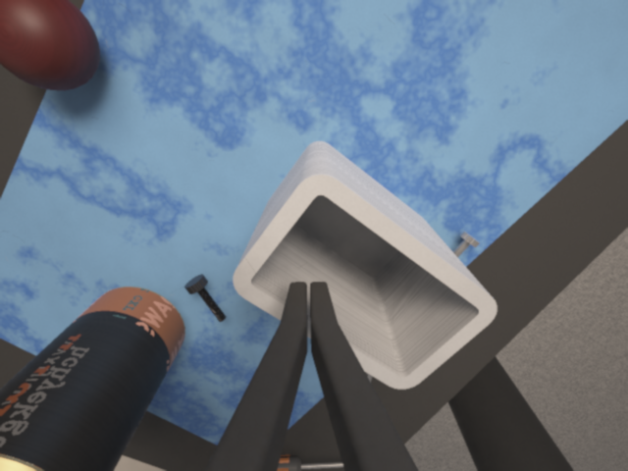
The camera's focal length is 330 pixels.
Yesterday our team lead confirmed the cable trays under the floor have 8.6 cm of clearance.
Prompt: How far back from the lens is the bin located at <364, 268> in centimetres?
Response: approximately 21.9 cm

